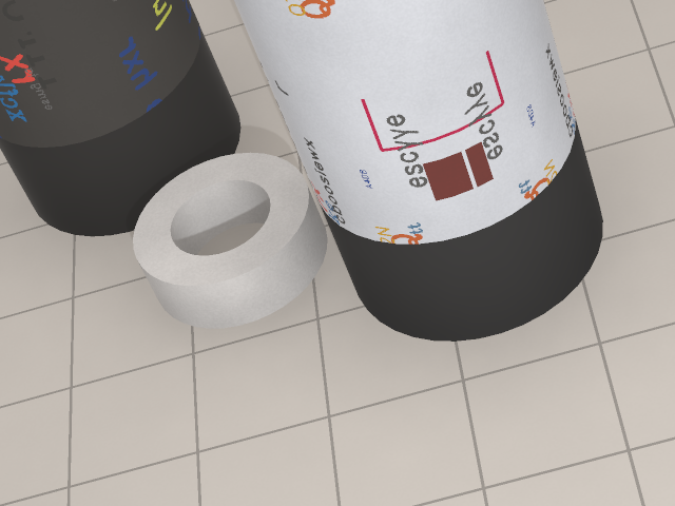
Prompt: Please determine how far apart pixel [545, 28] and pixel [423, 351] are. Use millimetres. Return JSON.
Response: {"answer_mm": 100}

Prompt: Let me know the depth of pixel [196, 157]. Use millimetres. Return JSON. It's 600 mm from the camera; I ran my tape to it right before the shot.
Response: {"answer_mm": 600}

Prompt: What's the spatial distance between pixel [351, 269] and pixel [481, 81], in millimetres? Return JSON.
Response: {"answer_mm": 87}

